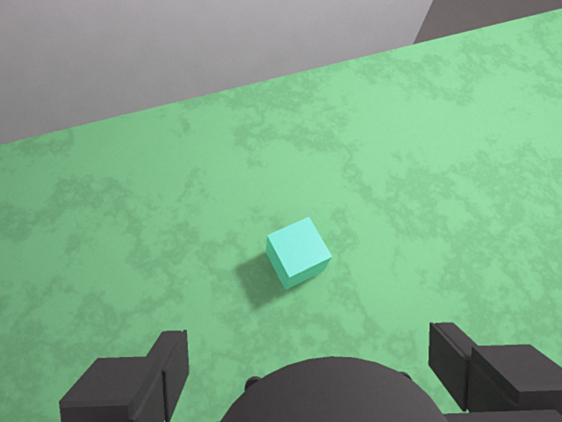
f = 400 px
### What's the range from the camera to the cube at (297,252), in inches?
about 13.4 inches

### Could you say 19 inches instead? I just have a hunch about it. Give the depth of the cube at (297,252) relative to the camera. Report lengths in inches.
about 13.4 inches

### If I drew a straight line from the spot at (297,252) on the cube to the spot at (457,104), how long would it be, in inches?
about 11.8 inches

